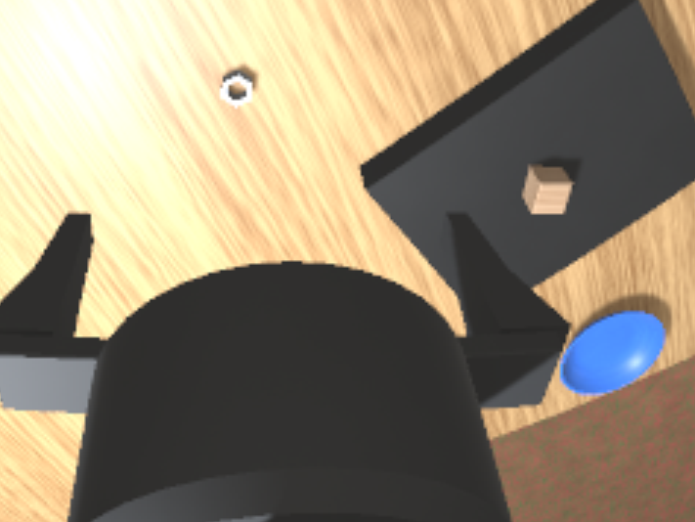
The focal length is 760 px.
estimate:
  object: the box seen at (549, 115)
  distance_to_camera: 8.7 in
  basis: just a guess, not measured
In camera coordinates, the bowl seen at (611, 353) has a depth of 26.9 in.
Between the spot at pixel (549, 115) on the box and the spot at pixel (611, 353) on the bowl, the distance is 11.4 in.
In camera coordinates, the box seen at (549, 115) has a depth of 19.1 in.
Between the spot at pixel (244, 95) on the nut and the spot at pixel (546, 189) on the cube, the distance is 8.1 in.
